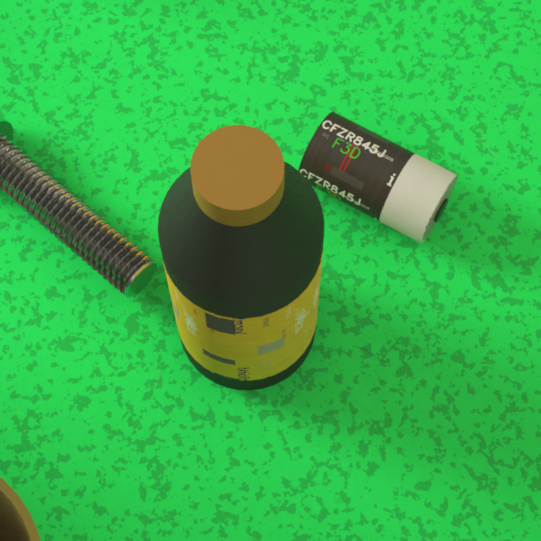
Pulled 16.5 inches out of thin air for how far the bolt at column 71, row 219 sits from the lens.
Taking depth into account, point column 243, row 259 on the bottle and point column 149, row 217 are 5.9 inches apart.
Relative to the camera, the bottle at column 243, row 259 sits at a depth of 17.3 inches.
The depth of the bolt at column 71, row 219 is 21.9 inches.
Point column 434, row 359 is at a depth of 21.9 inches.
